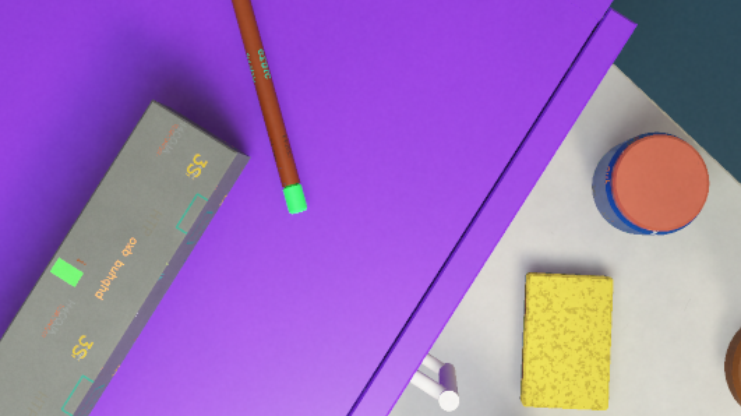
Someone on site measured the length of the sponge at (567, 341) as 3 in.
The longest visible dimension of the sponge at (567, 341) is 3 in.
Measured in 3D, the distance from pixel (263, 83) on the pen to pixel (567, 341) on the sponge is 15 in.
